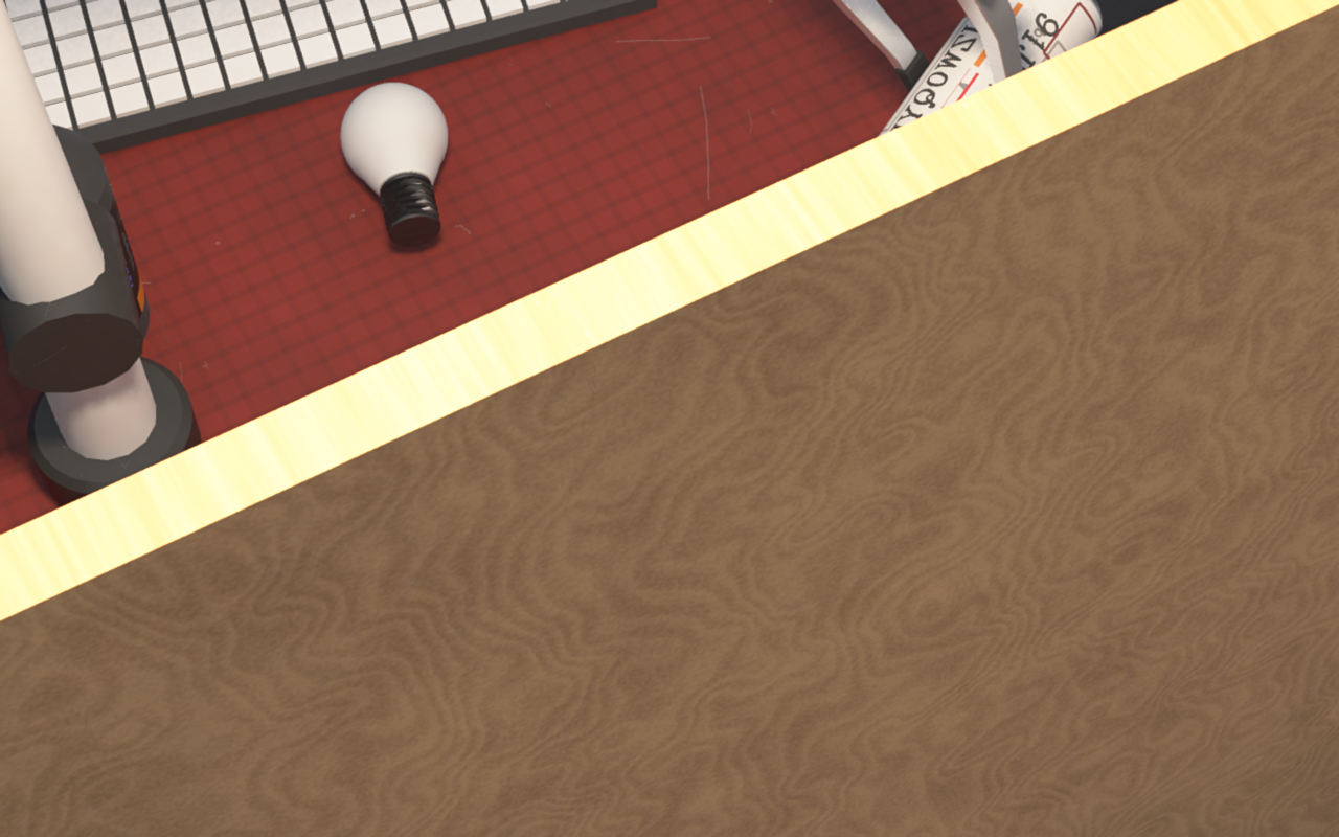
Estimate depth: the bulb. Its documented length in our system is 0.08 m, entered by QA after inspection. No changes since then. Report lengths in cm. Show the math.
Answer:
Actual size = 8.0 cm (your figure)
Edges: (394, 83), (394, 242)
Apparent size = 242 − 83 = 159 px
Focal length ≈ 2900 px
Distance from the camera = focal length × actual size / apparent size = 2900 × 8.0 / 159 = 145.9 cm
